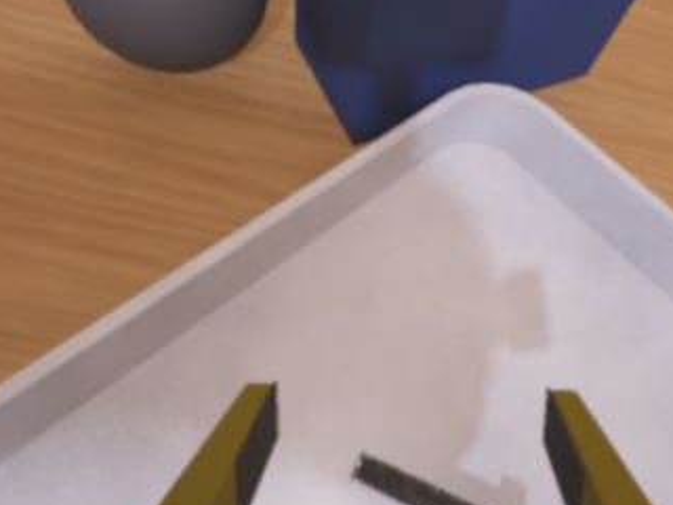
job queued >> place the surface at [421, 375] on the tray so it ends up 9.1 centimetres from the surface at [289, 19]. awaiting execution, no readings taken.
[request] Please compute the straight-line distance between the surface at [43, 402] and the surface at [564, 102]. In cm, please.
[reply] 20.8 cm
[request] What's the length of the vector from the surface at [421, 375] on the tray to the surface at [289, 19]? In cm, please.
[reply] 15.8 cm
